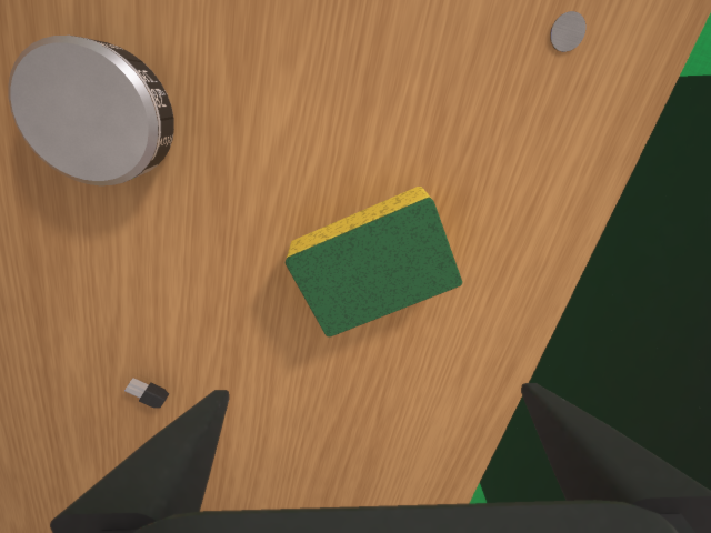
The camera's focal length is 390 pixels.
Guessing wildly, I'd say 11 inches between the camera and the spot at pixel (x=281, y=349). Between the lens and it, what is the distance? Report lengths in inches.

13.8 inches.

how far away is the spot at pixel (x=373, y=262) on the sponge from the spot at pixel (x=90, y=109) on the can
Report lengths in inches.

7.8 inches.

